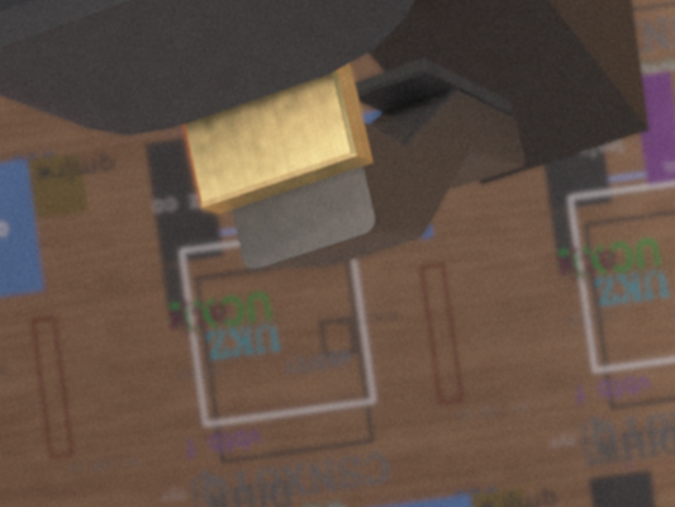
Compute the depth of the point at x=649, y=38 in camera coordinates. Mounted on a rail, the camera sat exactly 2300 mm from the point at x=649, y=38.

2300 mm

